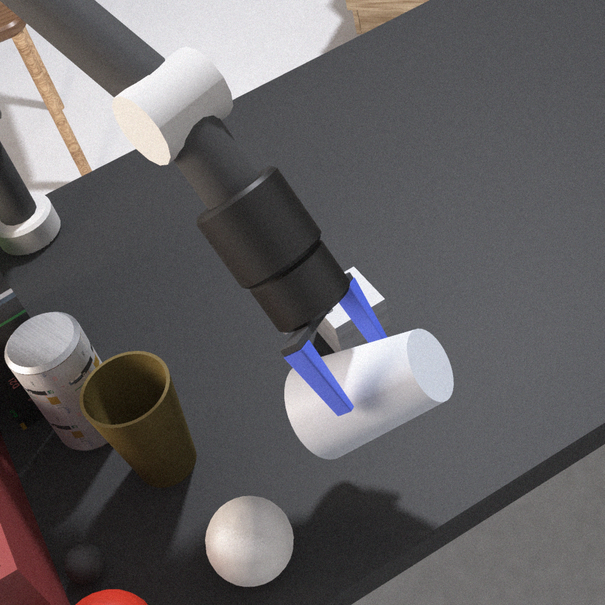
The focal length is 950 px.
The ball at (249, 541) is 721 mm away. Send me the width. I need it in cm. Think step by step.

Distance ≈ 72.1 cm (your figure)
Opposite edges: (205, 541), (293, 541)
Apparent size = 293 - 205 = 88 px
Actual size = distance * apparent size / focal length = 72.1 * 88 / 950 = 6.7 cm
